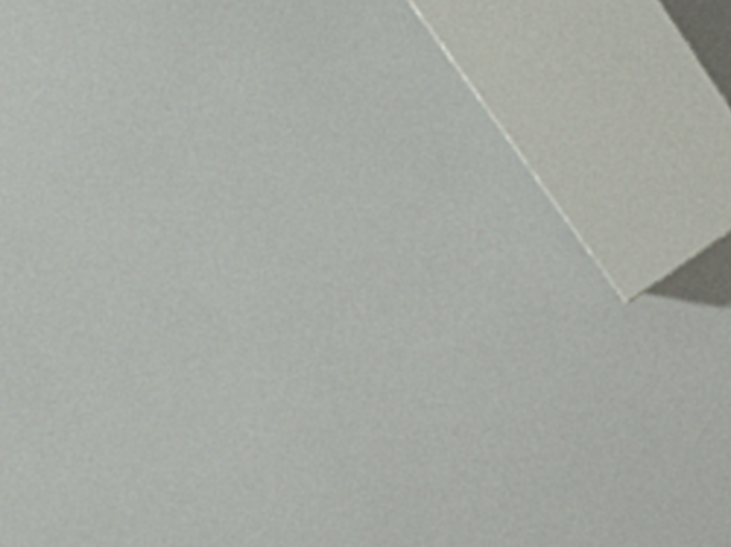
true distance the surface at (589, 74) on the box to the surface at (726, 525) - 122 mm
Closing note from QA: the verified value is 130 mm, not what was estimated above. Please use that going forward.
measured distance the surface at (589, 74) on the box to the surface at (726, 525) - 130 mm
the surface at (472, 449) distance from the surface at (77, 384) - 108 mm
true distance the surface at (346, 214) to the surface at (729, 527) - 135 mm
